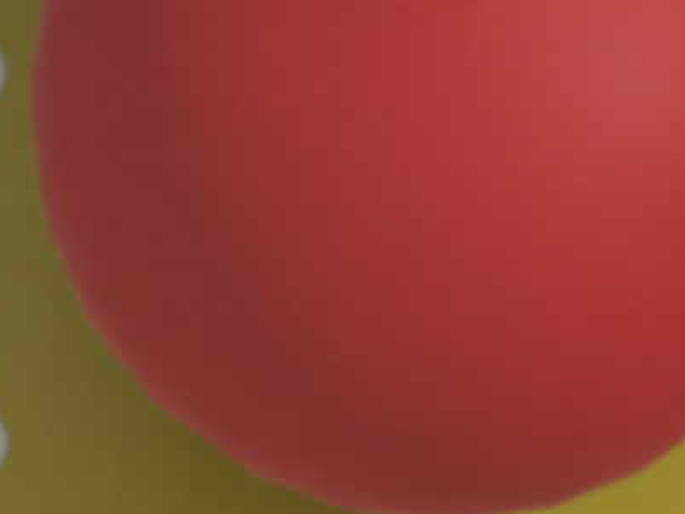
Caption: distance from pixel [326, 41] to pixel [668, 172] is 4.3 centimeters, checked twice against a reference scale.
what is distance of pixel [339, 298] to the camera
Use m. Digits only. 0.927
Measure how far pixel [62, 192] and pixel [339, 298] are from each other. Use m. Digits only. 0.044
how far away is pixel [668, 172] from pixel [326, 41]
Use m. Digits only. 0.043
